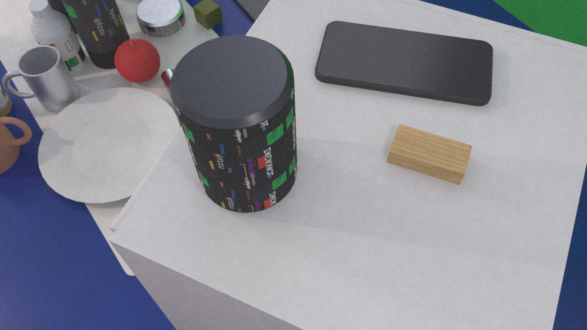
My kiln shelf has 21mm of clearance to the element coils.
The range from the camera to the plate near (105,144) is 838mm.
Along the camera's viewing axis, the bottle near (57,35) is 845mm out.
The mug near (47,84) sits 824mm from the camera.
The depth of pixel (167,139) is 830mm.
